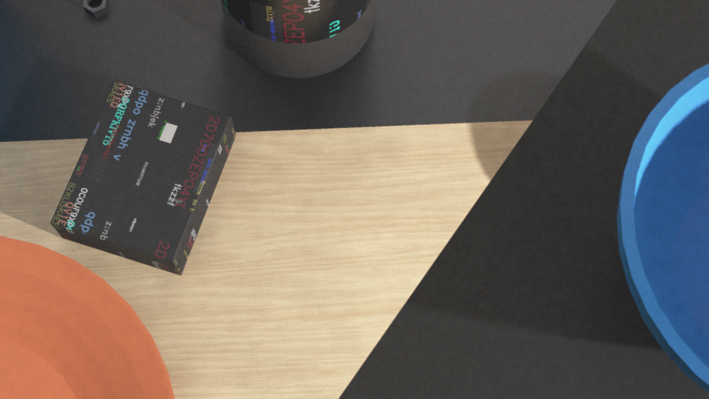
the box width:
2.8 in
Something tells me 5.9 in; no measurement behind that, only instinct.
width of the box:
2.8 in
